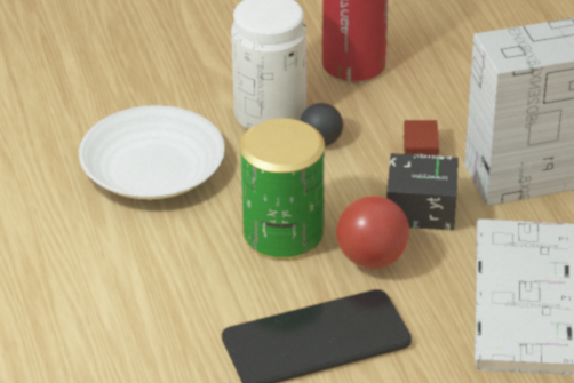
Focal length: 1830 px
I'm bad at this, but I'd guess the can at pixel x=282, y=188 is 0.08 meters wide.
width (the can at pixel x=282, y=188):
0.07 meters
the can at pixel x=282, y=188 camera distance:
1.6 meters
